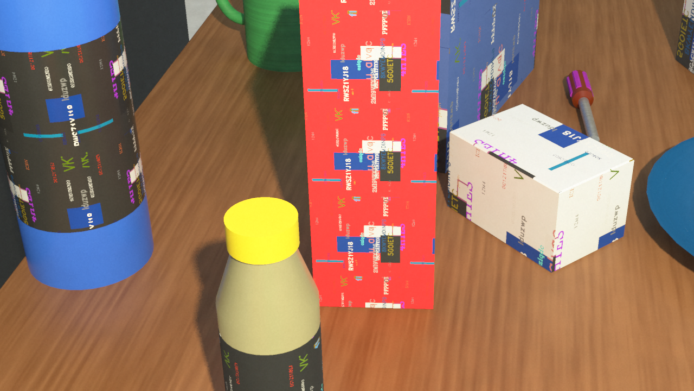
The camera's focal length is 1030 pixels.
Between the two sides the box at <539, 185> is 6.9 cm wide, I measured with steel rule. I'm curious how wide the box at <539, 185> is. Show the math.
Physical span = 6.9 cm (given)
So the width is 6.9 cm.
